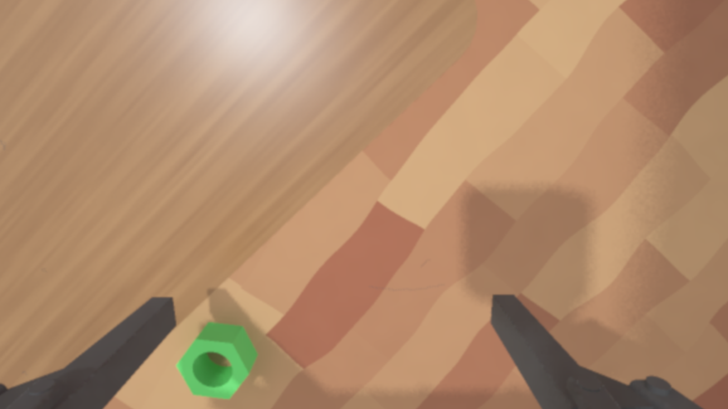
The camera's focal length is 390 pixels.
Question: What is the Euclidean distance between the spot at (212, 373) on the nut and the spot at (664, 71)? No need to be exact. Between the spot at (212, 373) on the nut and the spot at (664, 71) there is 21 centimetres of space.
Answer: 21 centimetres

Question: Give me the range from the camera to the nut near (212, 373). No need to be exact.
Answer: 16 centimetres

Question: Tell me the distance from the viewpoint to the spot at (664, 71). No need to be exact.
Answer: 14 centimetres

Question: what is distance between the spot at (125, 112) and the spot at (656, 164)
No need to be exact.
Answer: 20 centimetres

